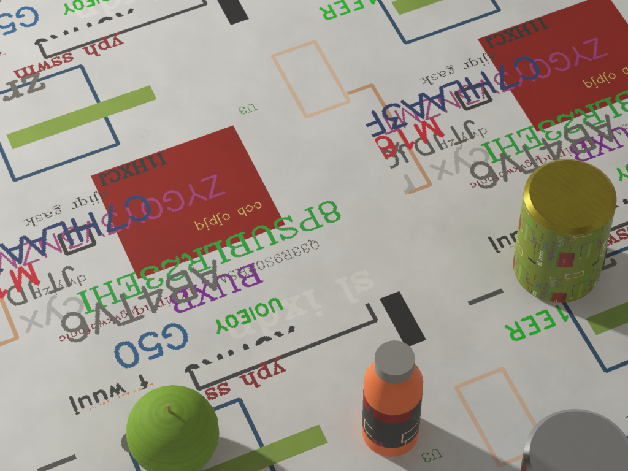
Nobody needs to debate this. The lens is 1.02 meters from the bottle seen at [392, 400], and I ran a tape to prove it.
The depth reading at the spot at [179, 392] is 1.05 meters.
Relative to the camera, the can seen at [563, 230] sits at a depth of 1.07 meters.
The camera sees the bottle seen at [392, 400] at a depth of 1.02 meters.
